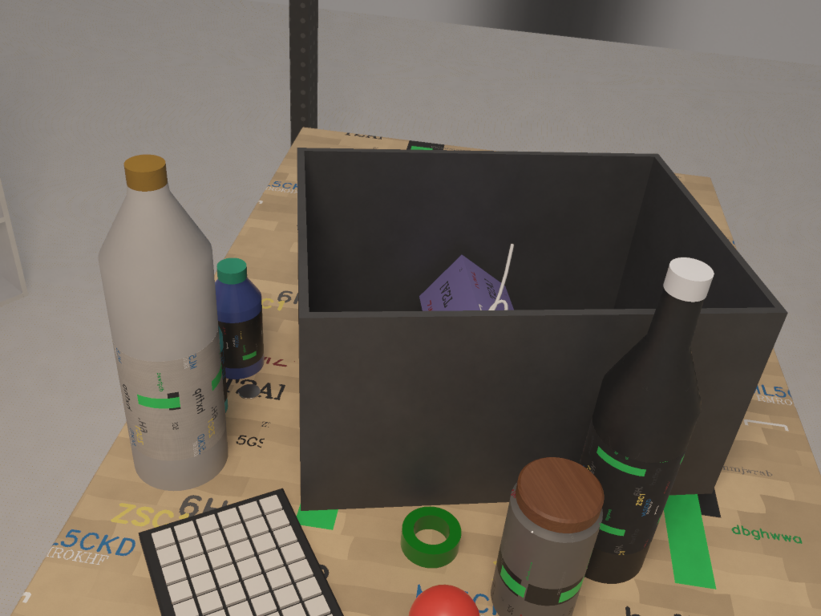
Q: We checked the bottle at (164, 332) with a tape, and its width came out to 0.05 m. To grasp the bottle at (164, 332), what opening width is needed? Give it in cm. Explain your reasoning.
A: Actual span = 5.0 cm, as given
So the width is 5.0 cm.
